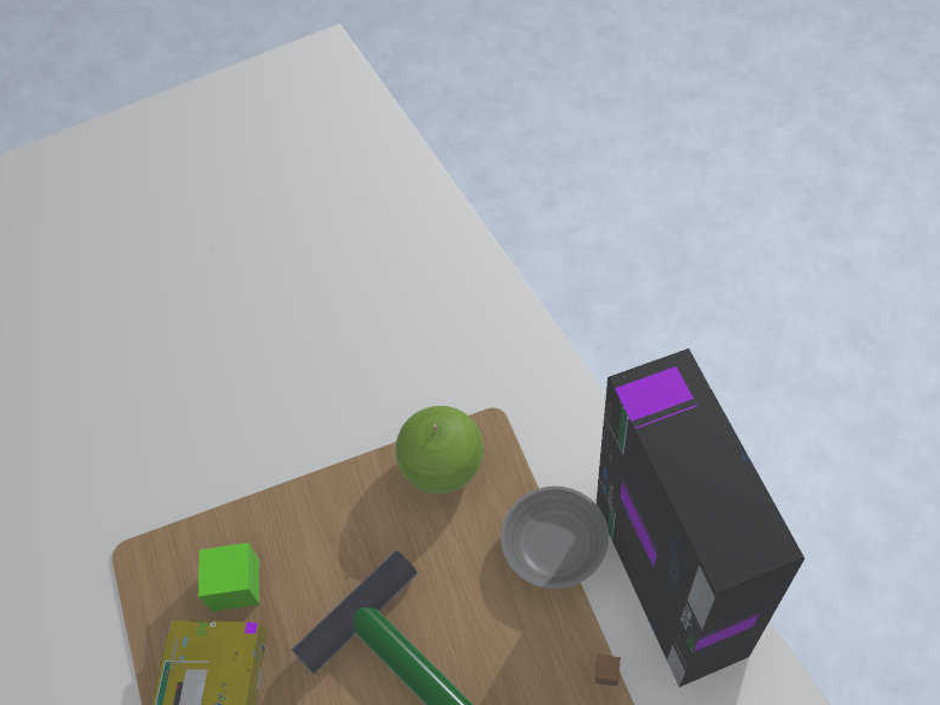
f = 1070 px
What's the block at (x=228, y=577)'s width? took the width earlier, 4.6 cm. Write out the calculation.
Real size = 4.6 cm (your figure)
Answer: 4.6 cm
